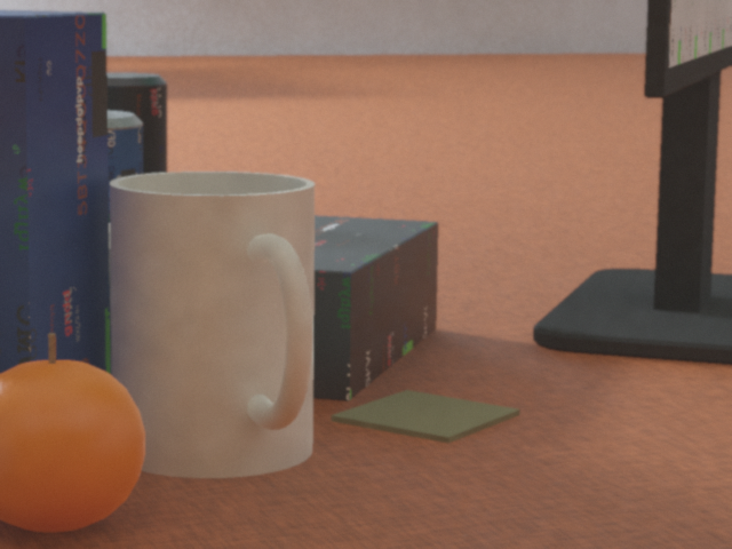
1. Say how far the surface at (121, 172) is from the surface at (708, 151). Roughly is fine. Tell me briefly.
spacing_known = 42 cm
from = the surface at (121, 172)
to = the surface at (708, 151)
According to the information above, 42 cm.
